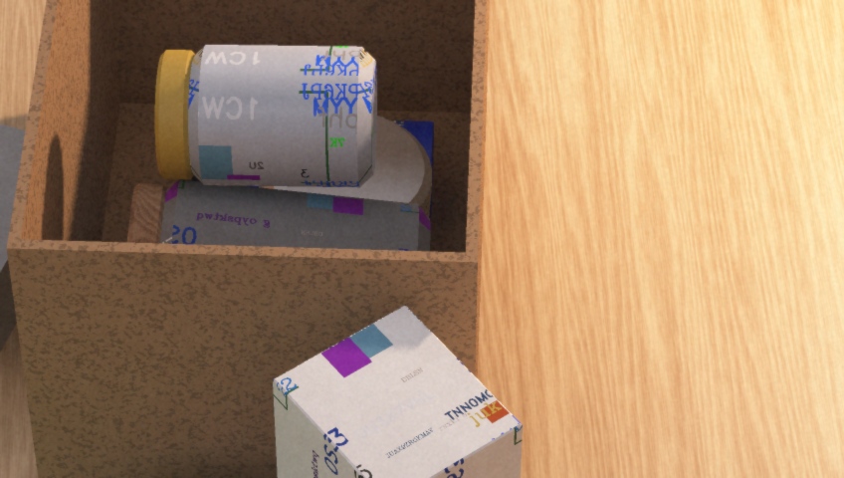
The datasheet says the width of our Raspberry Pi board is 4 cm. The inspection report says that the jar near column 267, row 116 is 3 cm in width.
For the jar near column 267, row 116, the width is 3 cm.
